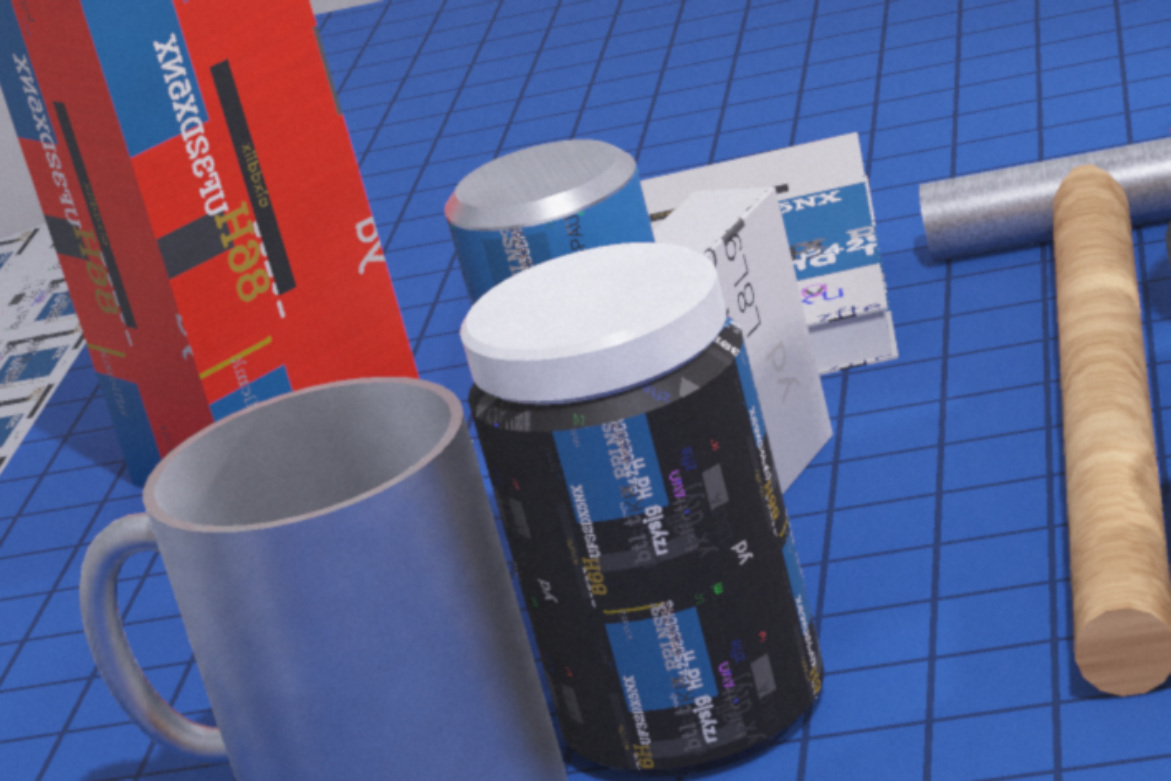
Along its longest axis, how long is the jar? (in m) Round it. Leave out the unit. 0.13
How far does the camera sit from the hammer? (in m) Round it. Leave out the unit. 0.88
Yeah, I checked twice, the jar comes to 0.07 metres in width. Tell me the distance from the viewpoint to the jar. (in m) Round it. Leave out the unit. 0.76
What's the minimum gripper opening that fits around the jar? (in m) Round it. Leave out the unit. 0.07
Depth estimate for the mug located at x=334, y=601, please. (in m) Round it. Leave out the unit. 0.74
